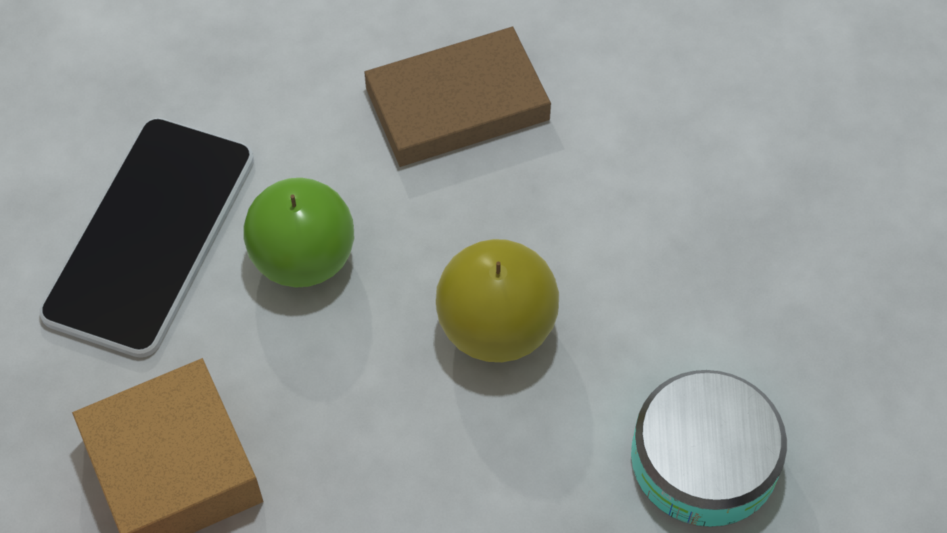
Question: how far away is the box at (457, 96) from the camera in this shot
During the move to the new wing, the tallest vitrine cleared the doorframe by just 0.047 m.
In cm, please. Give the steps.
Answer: Real size ≈ 10.6 cm
Edge pixels: (379, 120), (534, 71)
Size in the image = √((534 − 379)² + (120 − 71)²) = 163 px
Focal length ≈ 1610 px
Depth = focal length × real size / size in the image = 1610 × 10.6 / 163 = 104.7 cm
